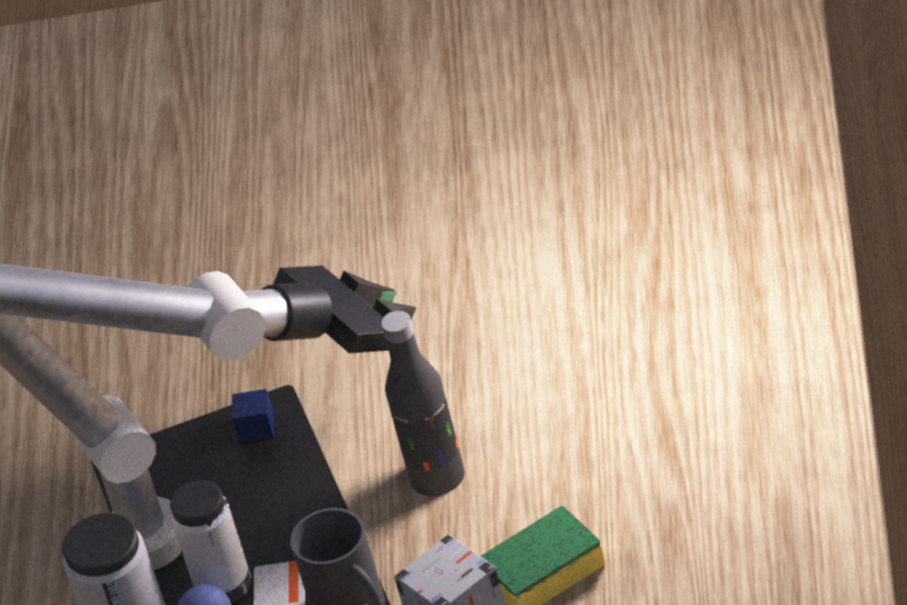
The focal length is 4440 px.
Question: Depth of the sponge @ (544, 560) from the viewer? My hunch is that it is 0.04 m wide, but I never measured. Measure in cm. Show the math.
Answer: True size ≈ 10.9 cm
Endpoints: (501, 585), (589, 531)
Apparent size = √((589 - 501)² + (585 - 531)²) = 103 px
Distance from the camera = focal length · true size / apparent size = 4440 · 10.9 / 103 = 469.9 cm
